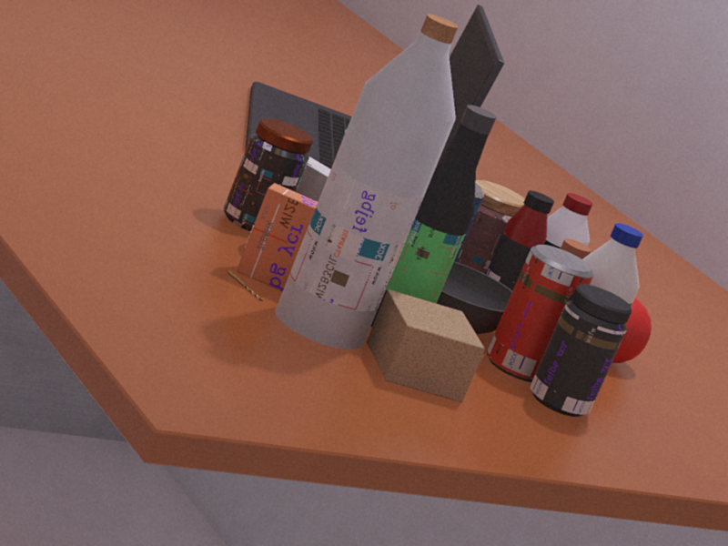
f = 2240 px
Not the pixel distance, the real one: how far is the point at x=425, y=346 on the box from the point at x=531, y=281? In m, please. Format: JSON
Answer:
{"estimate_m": 0.18}
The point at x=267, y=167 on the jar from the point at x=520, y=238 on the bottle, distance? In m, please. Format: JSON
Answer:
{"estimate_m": 0.28}
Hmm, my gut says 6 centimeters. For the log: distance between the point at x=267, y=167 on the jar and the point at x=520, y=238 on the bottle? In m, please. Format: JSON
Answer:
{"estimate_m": 0.28}
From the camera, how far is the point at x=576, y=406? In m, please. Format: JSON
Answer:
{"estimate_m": 2.12}
